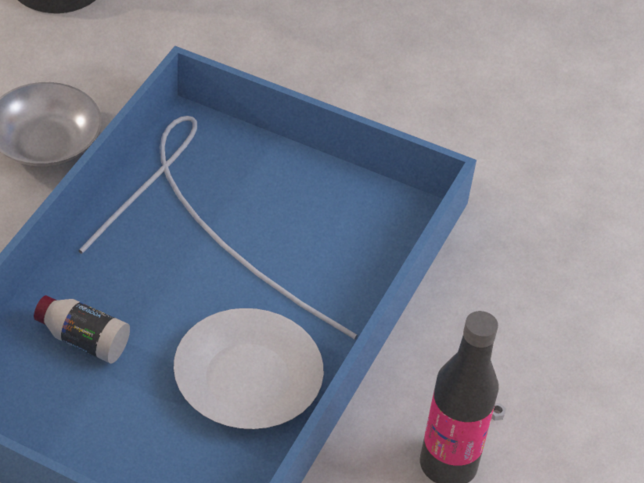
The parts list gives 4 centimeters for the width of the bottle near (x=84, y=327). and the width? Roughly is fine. 4 centimeters
